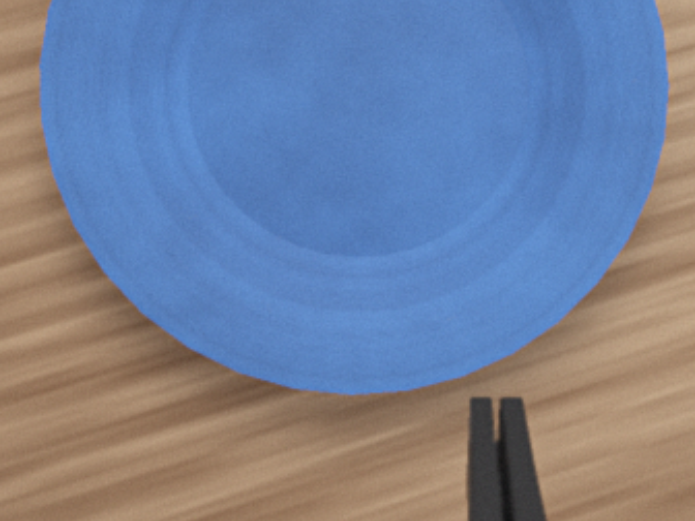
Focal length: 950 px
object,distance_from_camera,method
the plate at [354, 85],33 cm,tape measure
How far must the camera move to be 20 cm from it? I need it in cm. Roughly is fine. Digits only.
13
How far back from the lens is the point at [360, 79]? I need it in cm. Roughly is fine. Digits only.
33
